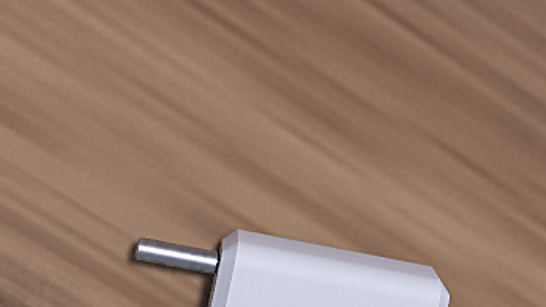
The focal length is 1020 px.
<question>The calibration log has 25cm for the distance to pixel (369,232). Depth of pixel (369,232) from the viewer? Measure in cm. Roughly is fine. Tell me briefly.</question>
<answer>25cm from the camera.</answer>
